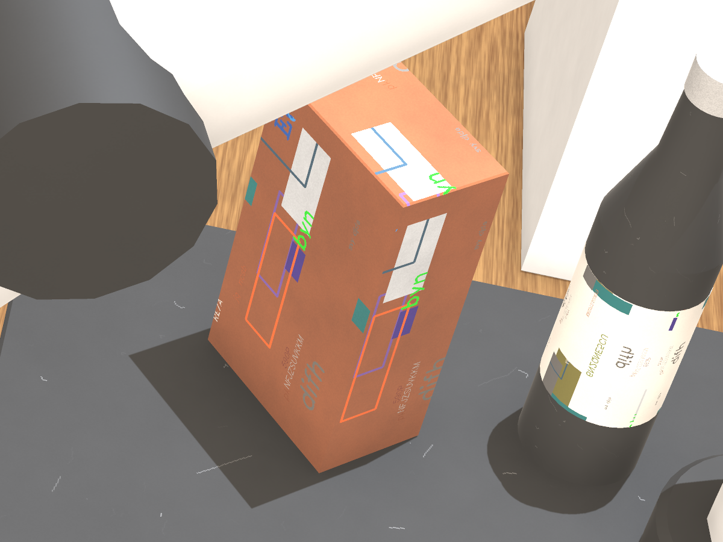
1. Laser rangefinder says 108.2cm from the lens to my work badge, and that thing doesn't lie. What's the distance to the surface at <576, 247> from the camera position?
271.8cm
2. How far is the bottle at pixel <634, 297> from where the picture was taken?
116.9cm
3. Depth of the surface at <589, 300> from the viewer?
118.7cm
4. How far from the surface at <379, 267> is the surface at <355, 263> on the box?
1.7cm
